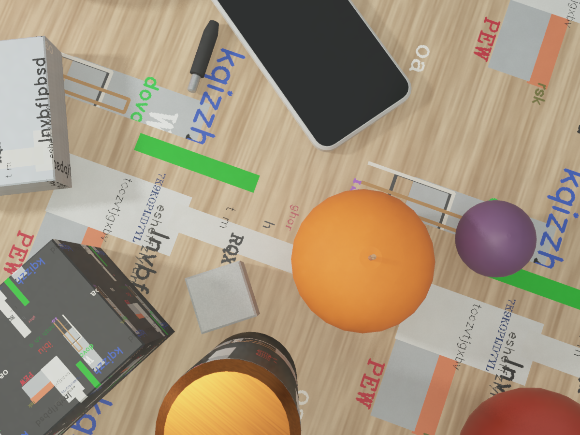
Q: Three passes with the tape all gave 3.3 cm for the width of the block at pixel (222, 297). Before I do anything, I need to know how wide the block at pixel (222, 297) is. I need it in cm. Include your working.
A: Physical size = 3.3 cm, as given
So the width is 3.3 cm.
